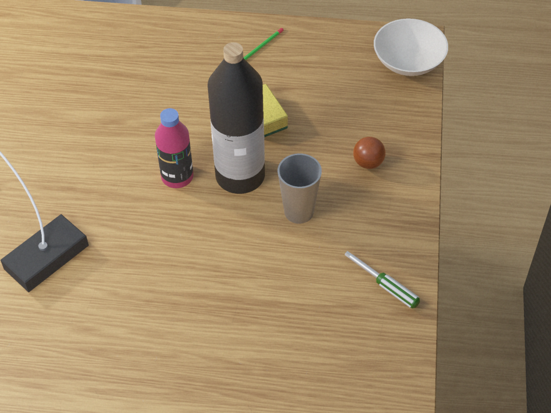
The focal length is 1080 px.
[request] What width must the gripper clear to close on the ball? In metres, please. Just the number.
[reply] 0.06
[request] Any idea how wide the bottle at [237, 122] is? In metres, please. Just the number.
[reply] 0.09
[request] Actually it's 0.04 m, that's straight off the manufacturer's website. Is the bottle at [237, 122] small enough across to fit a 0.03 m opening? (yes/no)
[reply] No
